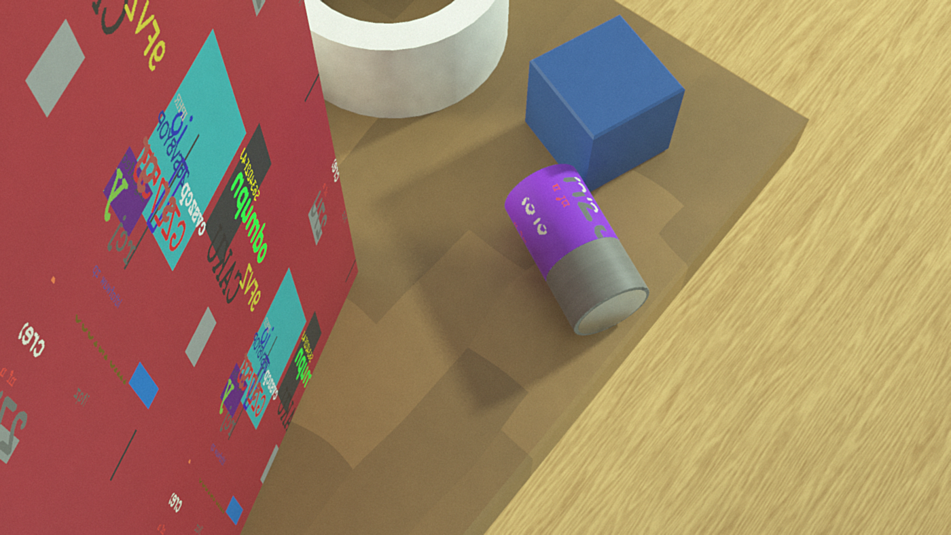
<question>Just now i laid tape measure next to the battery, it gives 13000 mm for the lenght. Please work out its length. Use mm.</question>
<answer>That 13000 mm doesn't fit this picture. I'd estimate 67 mm.</answer>
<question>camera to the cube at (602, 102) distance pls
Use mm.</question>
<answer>The cube at (602, 102) sits about 444 mm away.</answer>
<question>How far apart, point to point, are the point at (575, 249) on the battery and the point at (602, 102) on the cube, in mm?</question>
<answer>Somewhere around 61 mm.</answer>
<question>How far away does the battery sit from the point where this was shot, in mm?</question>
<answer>Maybe 429 mm.</answer>
